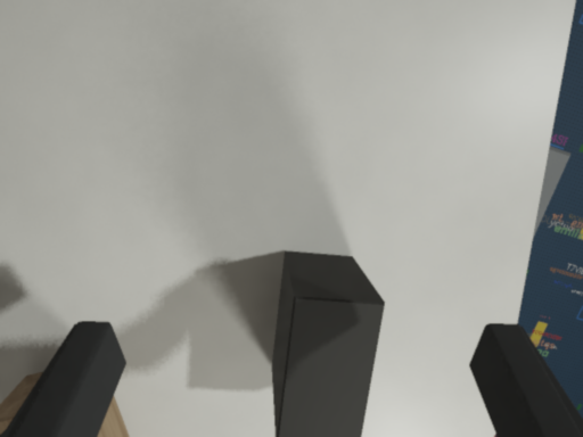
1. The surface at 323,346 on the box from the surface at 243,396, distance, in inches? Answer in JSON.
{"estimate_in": 3.8}
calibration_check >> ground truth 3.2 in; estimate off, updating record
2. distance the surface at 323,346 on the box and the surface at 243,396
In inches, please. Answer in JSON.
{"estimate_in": 3.2}
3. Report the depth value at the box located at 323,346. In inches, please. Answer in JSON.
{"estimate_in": 5.4}
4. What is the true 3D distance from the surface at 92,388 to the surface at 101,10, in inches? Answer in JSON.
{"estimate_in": 5.4}
